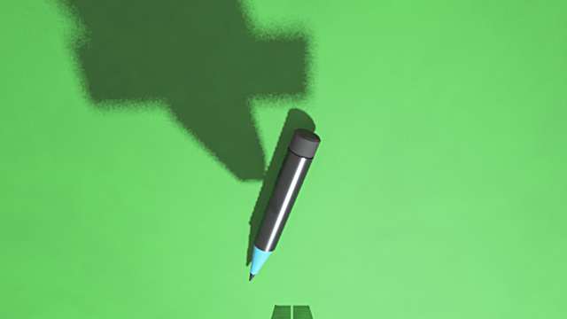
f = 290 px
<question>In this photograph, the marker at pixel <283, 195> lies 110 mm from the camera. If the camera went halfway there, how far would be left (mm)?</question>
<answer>It works out to 55 mm.</answer>
